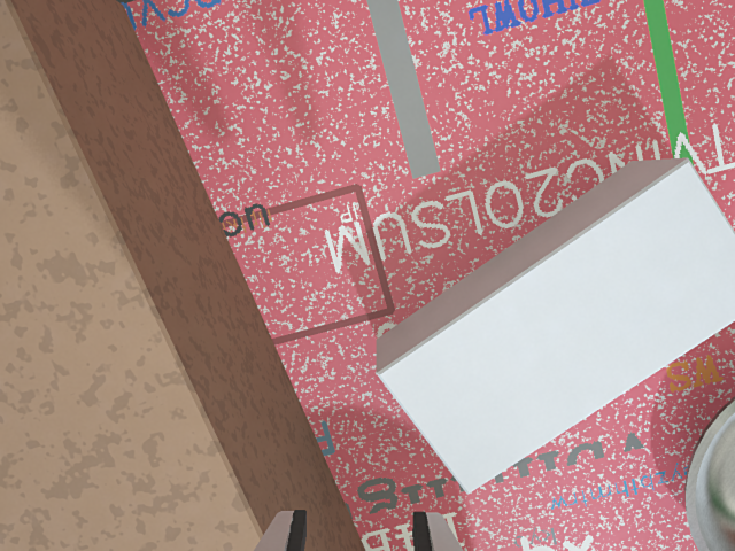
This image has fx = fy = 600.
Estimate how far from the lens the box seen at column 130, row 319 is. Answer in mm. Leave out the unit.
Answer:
124
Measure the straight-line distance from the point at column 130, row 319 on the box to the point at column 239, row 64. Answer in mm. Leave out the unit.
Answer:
97
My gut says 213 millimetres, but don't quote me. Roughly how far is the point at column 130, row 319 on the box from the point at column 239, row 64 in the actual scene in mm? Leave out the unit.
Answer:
97
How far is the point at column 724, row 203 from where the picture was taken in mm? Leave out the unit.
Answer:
190
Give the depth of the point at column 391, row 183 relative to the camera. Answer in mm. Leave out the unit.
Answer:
191
